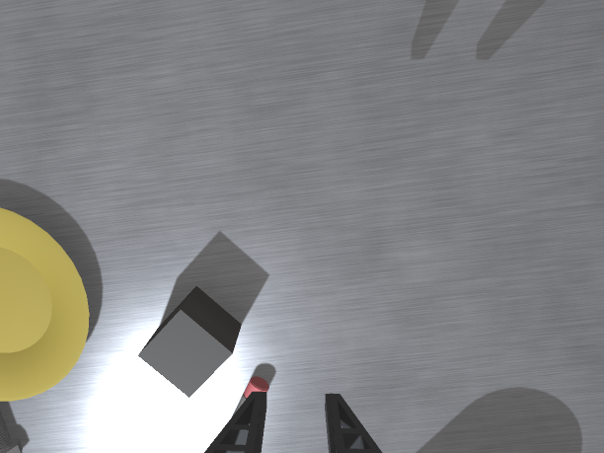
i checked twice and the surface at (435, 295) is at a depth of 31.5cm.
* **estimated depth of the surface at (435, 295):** 31.5cm.
